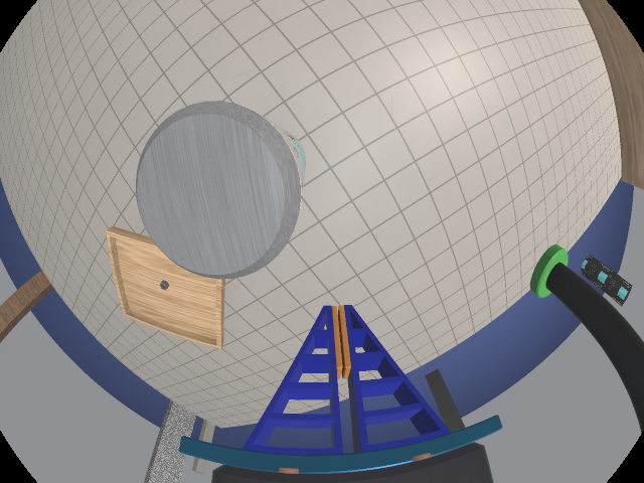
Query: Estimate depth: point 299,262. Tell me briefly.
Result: Roughly 8 in from the viewpoint.
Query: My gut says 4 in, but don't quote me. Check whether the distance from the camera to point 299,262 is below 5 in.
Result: no
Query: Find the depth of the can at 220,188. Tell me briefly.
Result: Depth: 2 in.
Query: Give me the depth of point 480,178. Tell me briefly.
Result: Around 7 in.
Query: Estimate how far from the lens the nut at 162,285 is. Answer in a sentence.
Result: I'd estimate 8 in.
